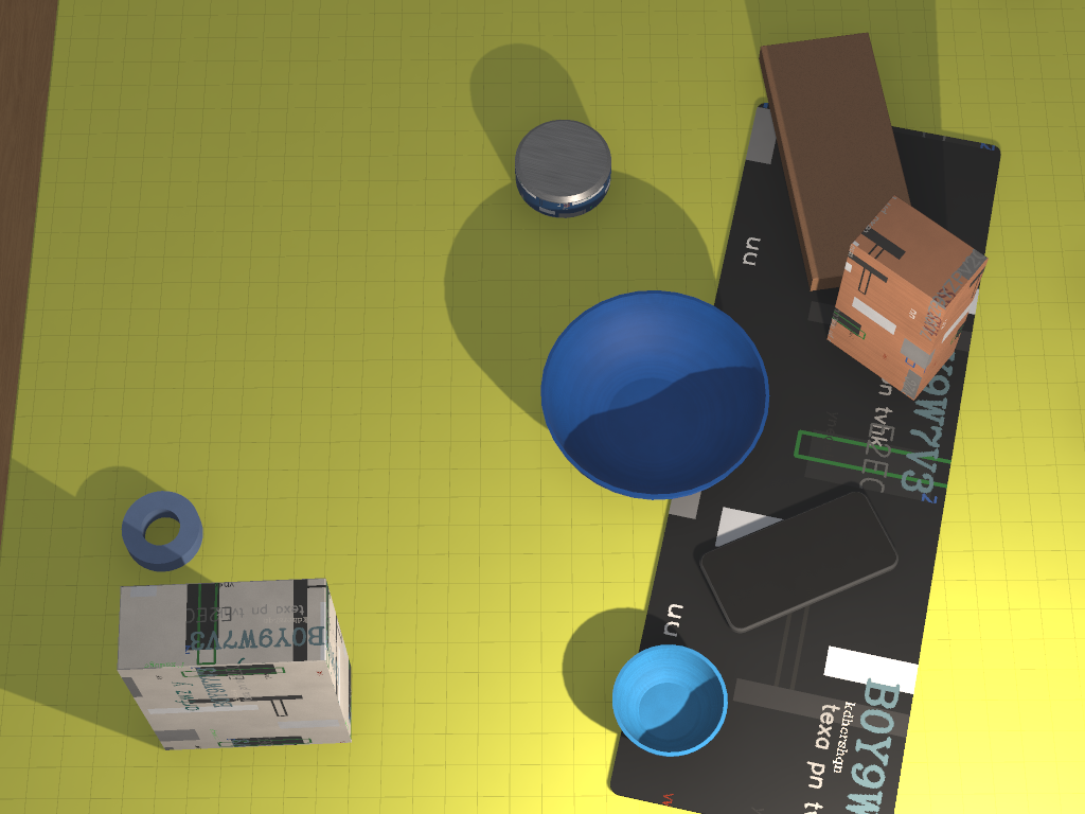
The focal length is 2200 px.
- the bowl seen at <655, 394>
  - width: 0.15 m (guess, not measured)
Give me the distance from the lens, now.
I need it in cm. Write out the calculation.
True size ≈ 18.3 cm
Endpoints: (577, 317), (732, 471)
Apparent size = √((732 − 577)² + (471 − 317)²) = 218 px
Depth = focal length × true size / apparent size = 2200 × 18.3 / 218 = 184.7 cm
